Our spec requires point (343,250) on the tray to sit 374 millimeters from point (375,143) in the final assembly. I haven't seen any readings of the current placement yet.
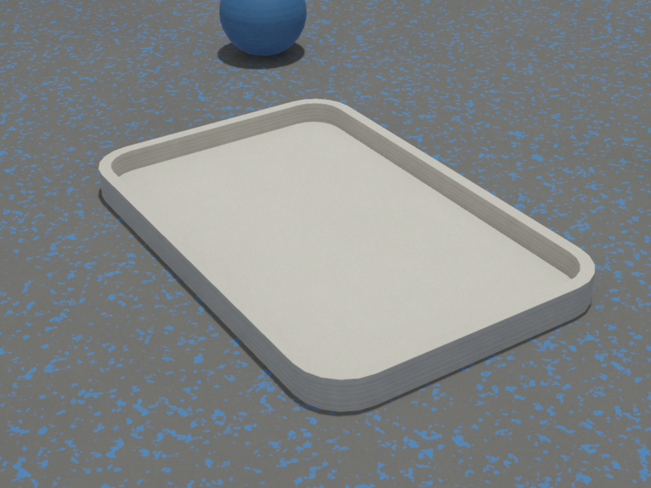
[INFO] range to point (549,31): 560 millimeters.
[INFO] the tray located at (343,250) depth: 373 millimeters.
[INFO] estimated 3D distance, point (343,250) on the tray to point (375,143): 78 millimeters.
